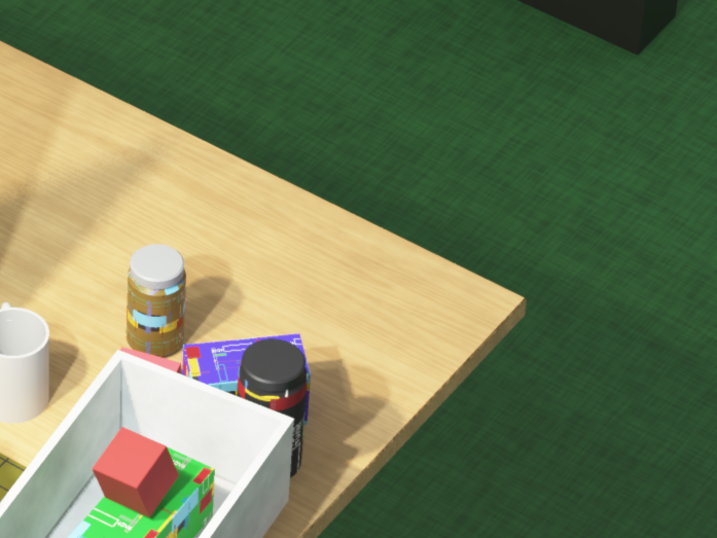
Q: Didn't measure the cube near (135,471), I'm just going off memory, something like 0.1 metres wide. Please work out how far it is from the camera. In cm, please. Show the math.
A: Actual size ≈ 7.5 cm
Edges: (105, 450), (166, 493)
Size in the image = √((166 - 105)² + (493 - 450)²) = 75 px
Focal length ≈ 4050 px
Depth = focal length × actual size / size in the image = 4050 × 7.5 / 75 = 405.0 cm
